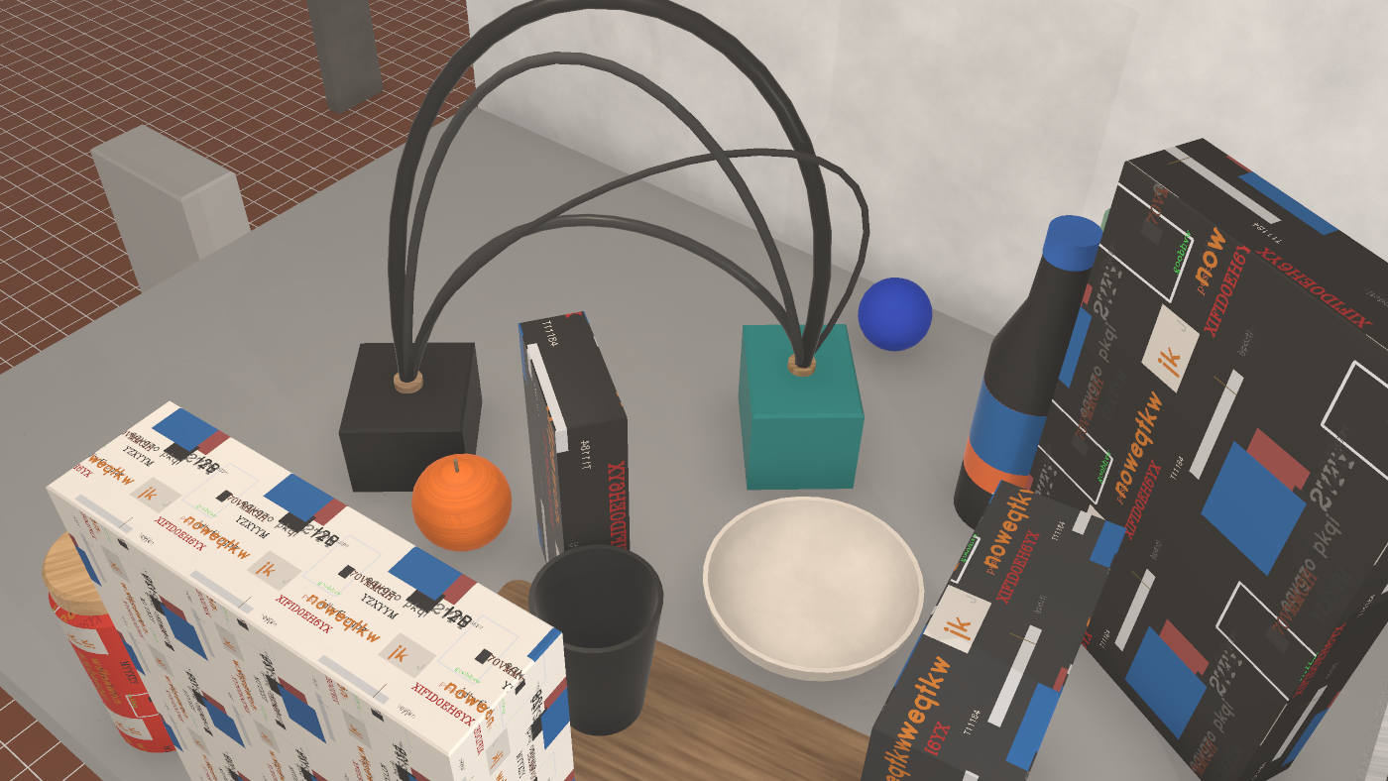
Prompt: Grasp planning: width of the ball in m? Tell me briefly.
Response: 0.055 m

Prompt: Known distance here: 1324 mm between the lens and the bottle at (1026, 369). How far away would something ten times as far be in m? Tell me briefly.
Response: It works out to 13.24 m.

